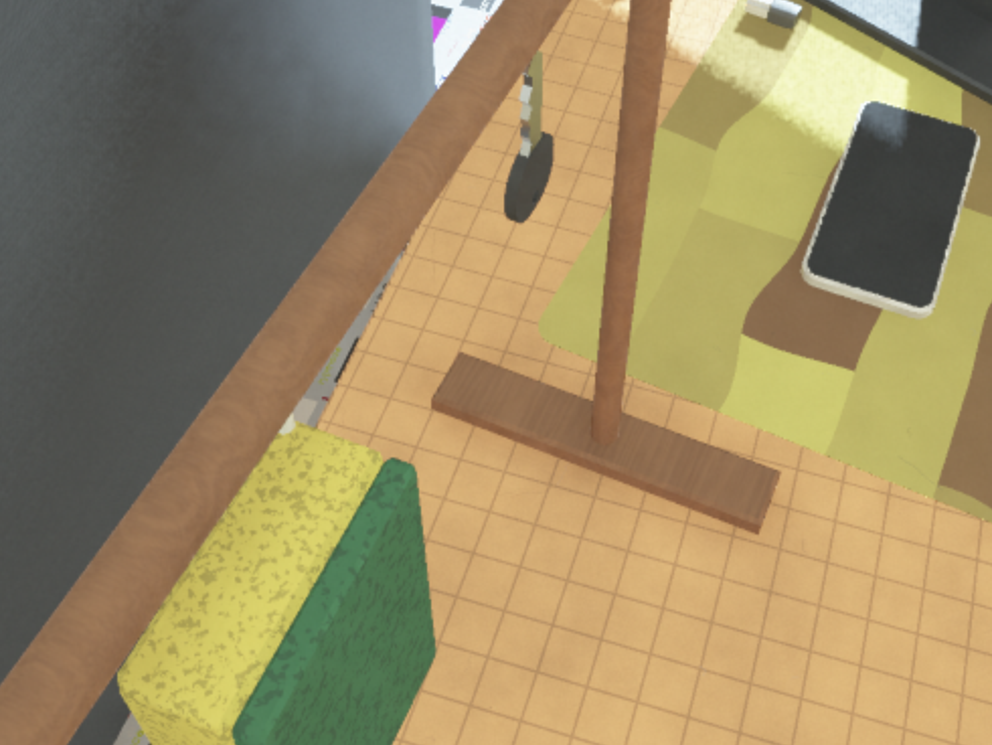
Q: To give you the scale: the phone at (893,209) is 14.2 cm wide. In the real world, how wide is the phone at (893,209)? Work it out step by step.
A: Actual size: about 14.2 cm, as given
Answer: 14.2 cm
